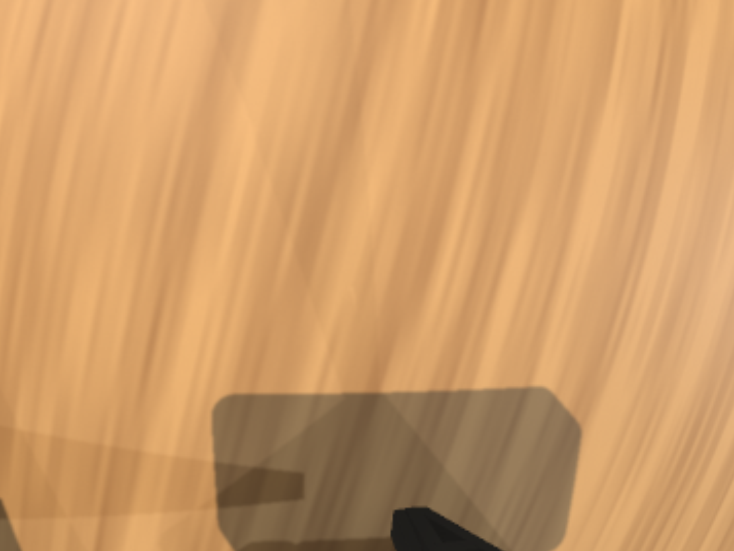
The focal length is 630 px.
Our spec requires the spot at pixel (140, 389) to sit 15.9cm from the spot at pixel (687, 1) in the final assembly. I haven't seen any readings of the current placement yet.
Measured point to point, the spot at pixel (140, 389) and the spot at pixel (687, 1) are 15.1cm apart.
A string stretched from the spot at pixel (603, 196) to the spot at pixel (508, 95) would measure 3cm.
